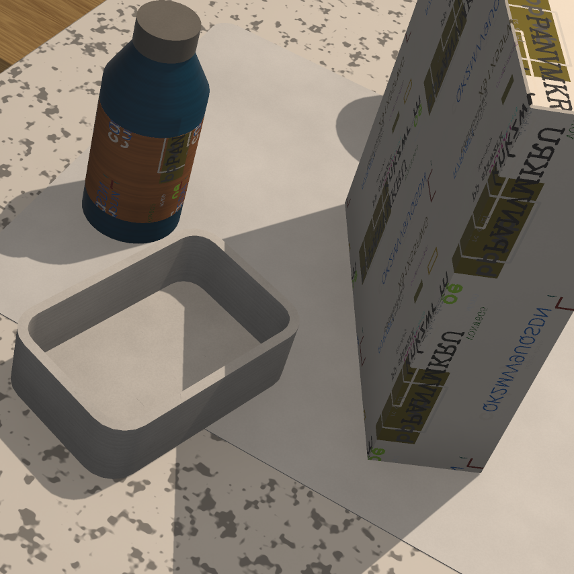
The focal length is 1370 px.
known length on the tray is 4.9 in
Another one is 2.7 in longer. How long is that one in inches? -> 7.6 in.
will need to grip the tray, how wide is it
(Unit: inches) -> 3.4 in.
